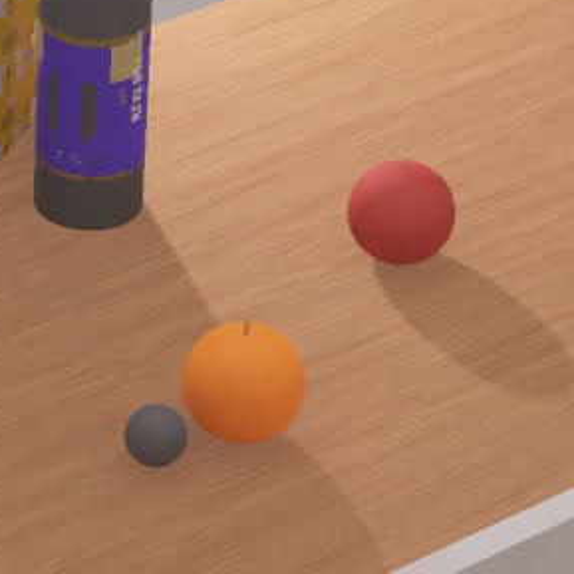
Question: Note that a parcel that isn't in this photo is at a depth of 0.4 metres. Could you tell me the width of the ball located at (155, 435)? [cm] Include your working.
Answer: Distance from the camera ≈ 257.2 cm
Edges: (126, 434), (187, 434)
Apparent size = 187 - 126 = 61 px
Focal length ≈ 4130 px
Physical size = distance from the camera * apparent size / focal length = 257.2 * 61 / 4130 = 3.8 cm
